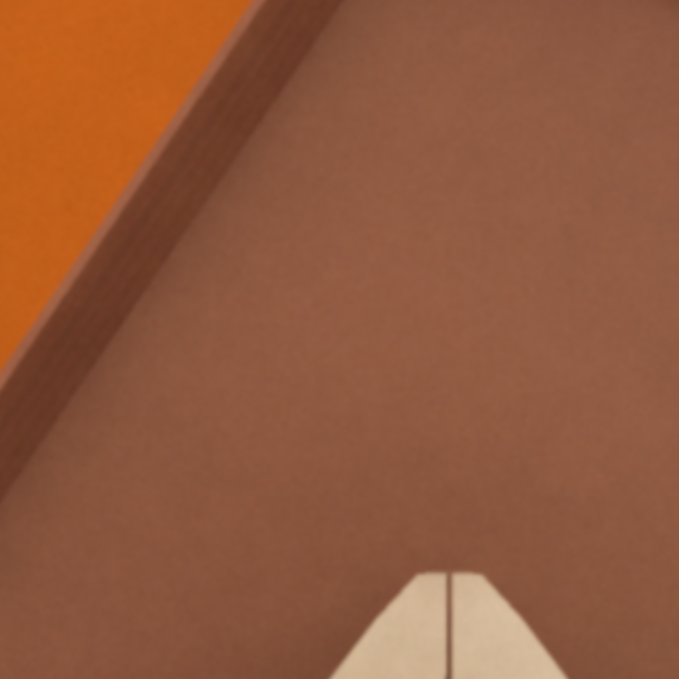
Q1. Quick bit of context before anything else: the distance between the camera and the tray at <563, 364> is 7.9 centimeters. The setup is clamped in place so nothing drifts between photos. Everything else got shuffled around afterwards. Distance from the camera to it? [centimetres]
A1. It's 7.9 centimetres.

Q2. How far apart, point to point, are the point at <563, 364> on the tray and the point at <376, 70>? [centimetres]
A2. It comes to 5.8 centimetres.

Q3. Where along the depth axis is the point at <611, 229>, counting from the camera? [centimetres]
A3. The camera is 8 centimetres from the point at <611, 229>.

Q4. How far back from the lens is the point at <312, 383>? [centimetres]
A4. The depth is 9.4 centimetres.

